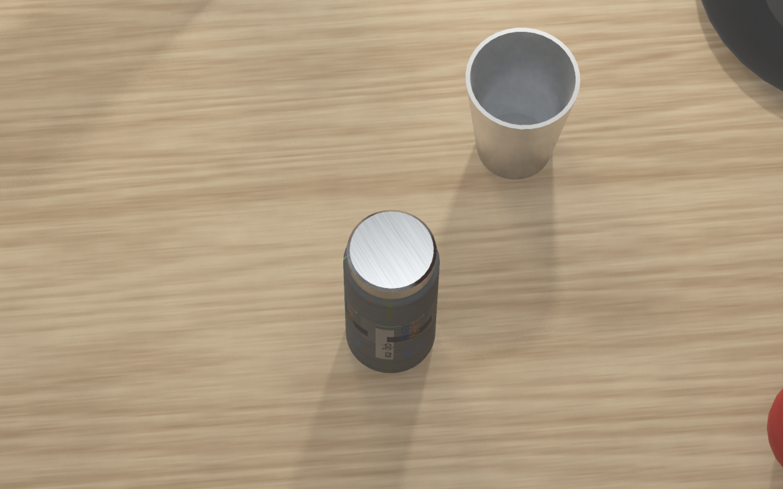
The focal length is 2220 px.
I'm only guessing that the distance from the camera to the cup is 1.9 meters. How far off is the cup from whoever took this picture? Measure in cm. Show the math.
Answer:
Real size ≈ 7.3 cm
Opposite edges: (465, 79), (564, 123)
Size in pixels = √((564 − 465)² + (123 − 79)²) = 108 px
Distance = focal length × real size / size in pixels = 2220 × 7.3 / 108 = 150.1 cm
